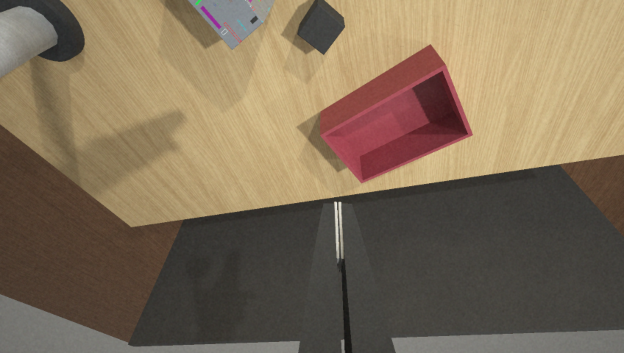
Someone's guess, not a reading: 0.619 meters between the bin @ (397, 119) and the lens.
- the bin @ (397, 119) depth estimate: 0.448 meters
